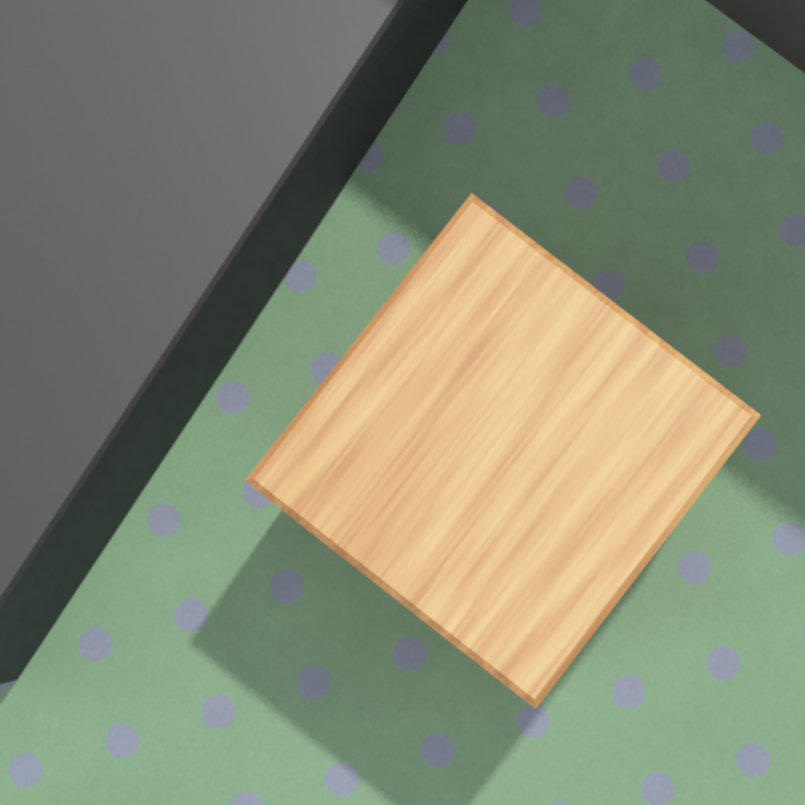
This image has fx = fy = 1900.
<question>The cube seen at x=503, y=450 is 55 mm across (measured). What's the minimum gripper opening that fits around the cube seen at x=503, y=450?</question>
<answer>55 mm</answer>
